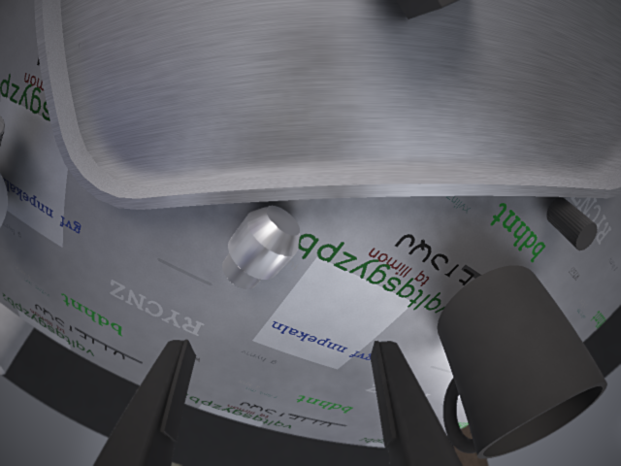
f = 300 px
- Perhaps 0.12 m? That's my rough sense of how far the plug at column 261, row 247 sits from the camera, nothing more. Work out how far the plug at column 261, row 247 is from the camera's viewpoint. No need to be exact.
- 0.11 m
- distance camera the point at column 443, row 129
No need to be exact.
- 0.1 m
